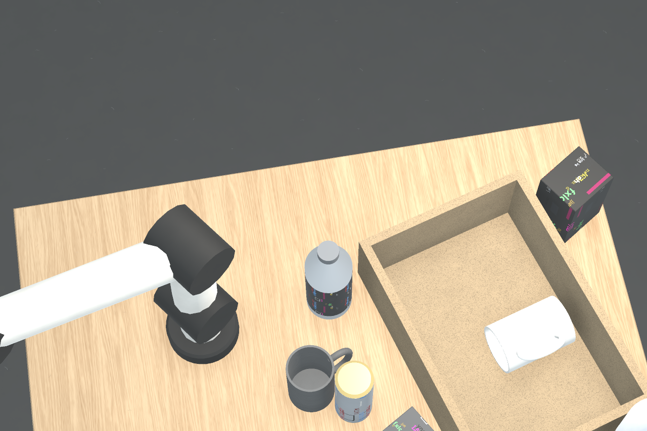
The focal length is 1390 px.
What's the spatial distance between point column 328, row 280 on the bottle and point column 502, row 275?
Approximately 0.3 meters

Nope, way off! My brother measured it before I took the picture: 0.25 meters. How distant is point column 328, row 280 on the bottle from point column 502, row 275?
0.25 meters

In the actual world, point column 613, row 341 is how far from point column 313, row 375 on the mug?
Approximately 0.36 meters

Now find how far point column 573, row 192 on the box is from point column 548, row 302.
Approximately 0.13 meters

